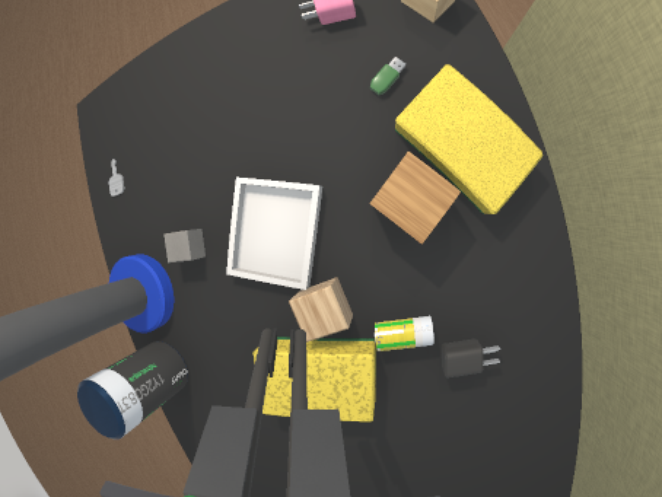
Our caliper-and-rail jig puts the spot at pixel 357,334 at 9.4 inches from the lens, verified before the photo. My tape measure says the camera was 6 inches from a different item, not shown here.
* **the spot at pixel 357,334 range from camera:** 9.4 inches
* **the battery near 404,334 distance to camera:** 8.4 inches
